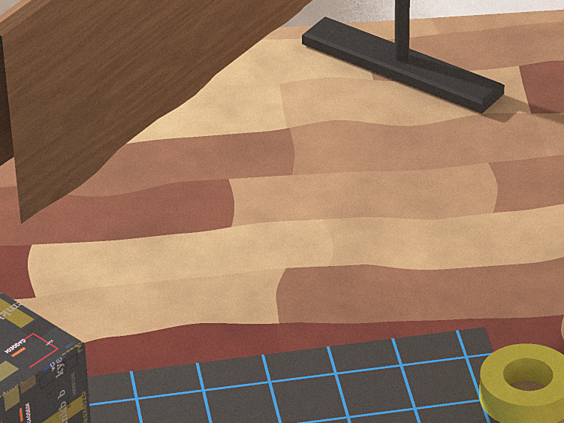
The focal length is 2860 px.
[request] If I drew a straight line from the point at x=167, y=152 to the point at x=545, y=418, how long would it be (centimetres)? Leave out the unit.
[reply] 39
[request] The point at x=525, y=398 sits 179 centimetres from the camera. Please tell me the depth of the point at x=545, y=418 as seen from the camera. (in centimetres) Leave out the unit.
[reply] 179
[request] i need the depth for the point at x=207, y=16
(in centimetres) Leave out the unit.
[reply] 184
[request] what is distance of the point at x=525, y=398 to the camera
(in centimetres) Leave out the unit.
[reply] 179
